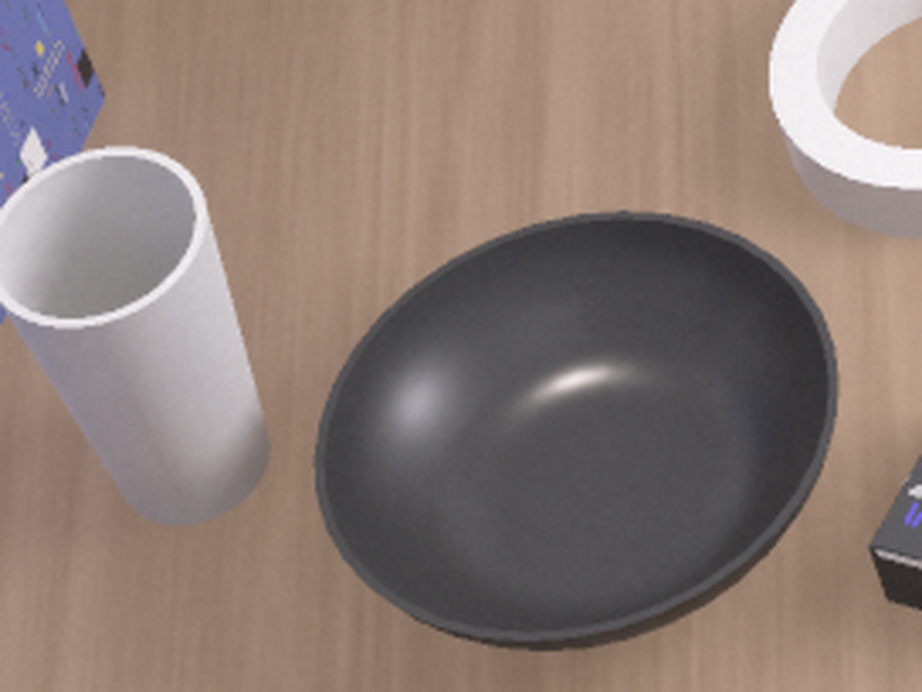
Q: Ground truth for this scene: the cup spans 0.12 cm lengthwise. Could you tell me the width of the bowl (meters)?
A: 0.15 metres
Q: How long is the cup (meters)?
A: About 0.12 metres, going by the photo. Is 0.12 cm a typo?
